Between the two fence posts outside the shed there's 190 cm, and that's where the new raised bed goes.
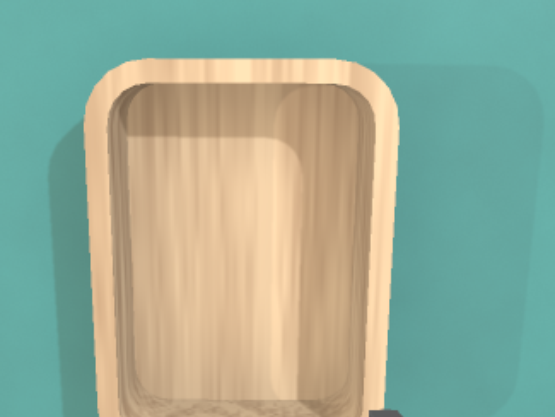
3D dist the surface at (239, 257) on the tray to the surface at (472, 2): 12.5 cm
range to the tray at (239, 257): 22 cm
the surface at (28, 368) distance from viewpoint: 22.9 cm
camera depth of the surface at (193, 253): 21.9 cm
